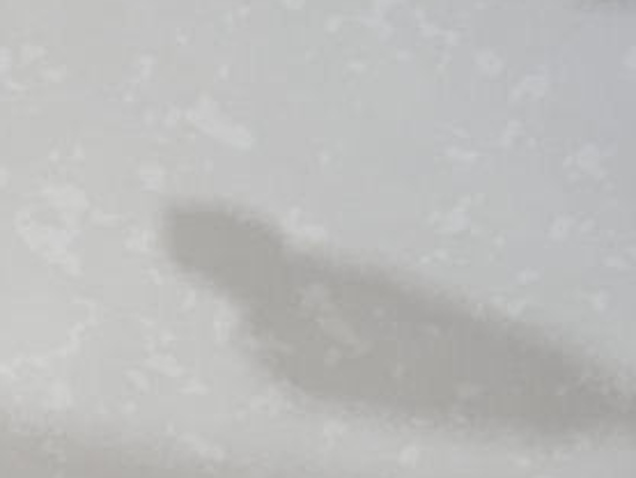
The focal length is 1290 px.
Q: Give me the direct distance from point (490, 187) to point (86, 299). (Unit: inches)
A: 2.9
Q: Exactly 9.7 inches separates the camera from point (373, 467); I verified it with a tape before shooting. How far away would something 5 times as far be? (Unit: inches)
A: 48.5
